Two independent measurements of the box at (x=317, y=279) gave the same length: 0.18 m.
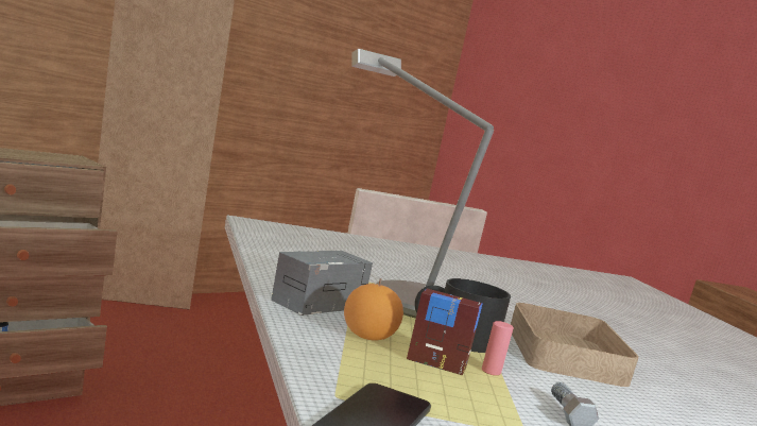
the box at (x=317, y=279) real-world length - 0.18 m.
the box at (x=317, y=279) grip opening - 0.116 m.
